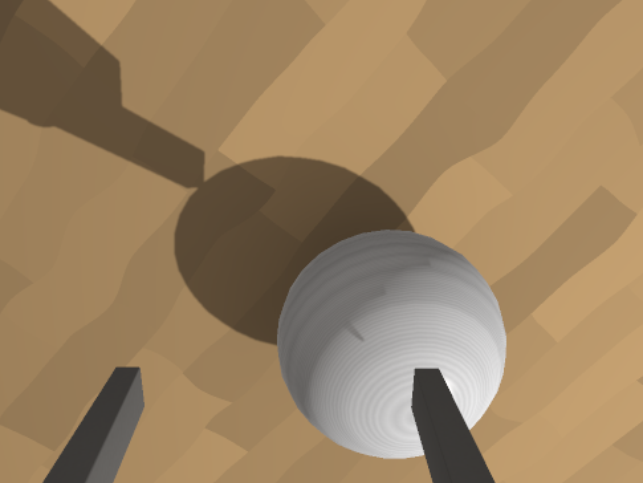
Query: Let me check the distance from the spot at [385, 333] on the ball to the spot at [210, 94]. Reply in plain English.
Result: Measured in 3D, the distance from the spot at [385, 333] on the ball to the spot at [210, 94] is 3.5 inches.
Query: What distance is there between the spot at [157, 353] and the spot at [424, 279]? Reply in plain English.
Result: In the real scene, the spot at [157, 353] and the spot at [424, 279] are separated by 4.3 inches, point to point.
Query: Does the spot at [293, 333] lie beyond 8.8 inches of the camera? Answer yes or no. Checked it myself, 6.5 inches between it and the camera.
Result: No
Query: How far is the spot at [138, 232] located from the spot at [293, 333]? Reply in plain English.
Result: As the crow flies, the spot at [138, 232] to the spot at [293, 333] is 2.6 inches.
